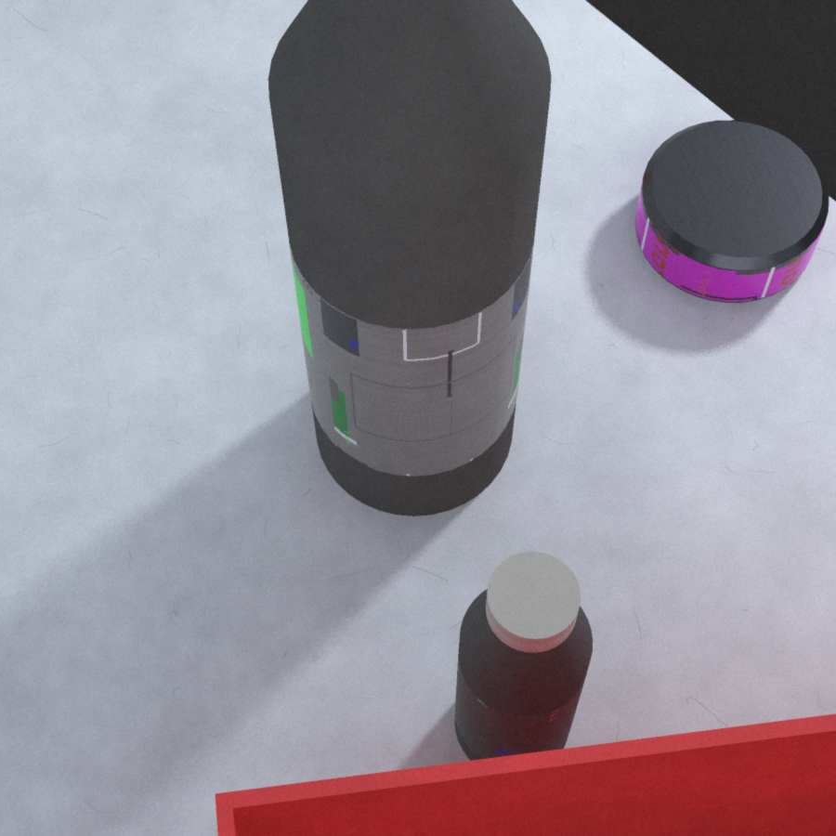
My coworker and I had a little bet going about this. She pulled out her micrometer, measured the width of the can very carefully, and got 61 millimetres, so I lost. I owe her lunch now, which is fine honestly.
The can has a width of 61 millimetres.
